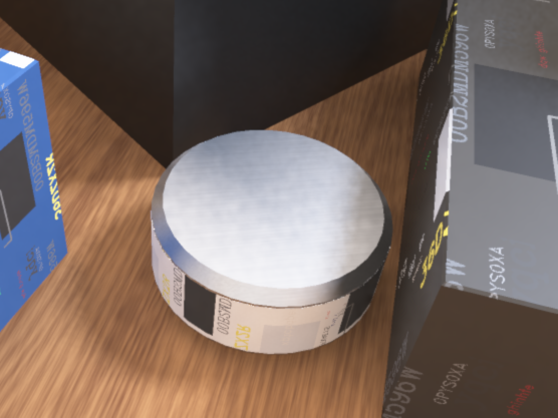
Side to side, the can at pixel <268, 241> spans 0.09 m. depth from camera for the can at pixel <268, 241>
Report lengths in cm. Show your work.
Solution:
Physical span ≈ 9.0 cm (as stated)
Endpoints: (152, 242), (390, 242)
Apparent span = 390 − 152 = 238 px
Focal length ≈ 670 px
Distance from the camera = focal length × physical span ÷ apparent span = 670 × 9.0 ÷ 238 = 25.3 cm
